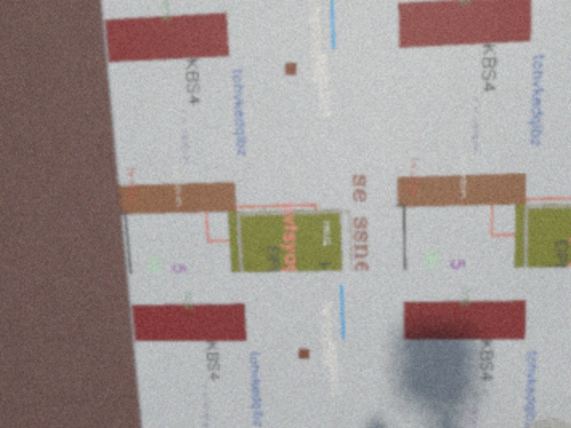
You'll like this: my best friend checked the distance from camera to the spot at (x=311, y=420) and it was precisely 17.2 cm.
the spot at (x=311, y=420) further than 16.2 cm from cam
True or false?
true

